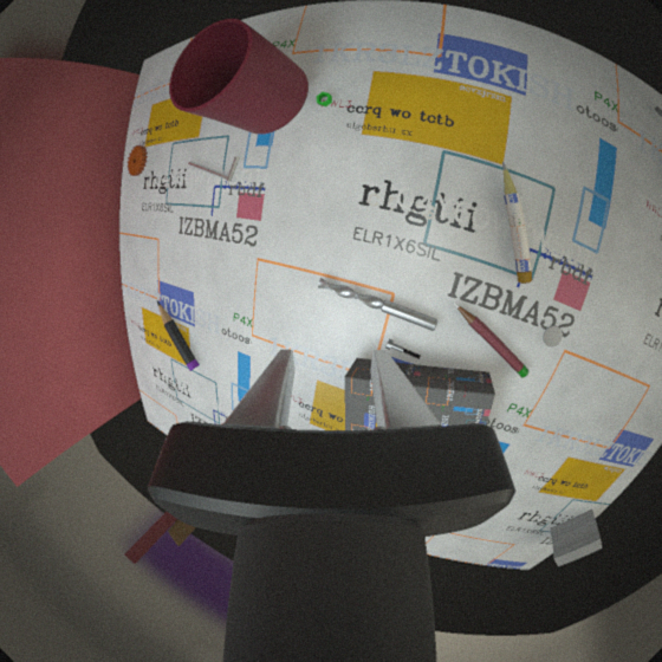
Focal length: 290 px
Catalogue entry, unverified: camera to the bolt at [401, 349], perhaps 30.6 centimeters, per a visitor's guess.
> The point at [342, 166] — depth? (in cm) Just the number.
21.9
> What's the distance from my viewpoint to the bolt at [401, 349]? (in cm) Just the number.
25.3
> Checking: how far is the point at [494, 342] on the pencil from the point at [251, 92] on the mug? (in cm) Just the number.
27.9
